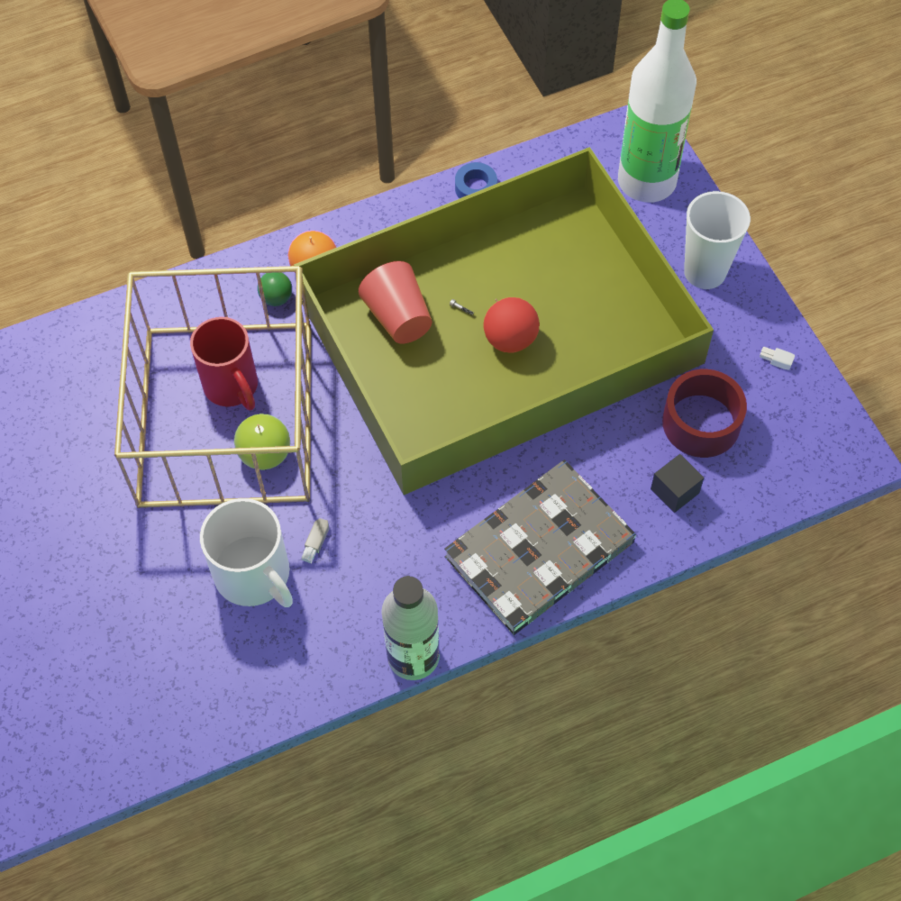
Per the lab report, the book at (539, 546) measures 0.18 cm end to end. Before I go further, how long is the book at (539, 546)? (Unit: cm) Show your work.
0.18 cm can't be right, so I'll go by the picture.
Distance: about 170.0 cm
Edge pixels: (477, 593), (601, 497)
Apparent size = sqrt((601 - 477)^2 + (593 - 497)^2) = 157 px
Focal length: about 1530 px
Physical size = distance * apparent size / focal length = 170.0 * 157 / 1530 = 17.4 cm
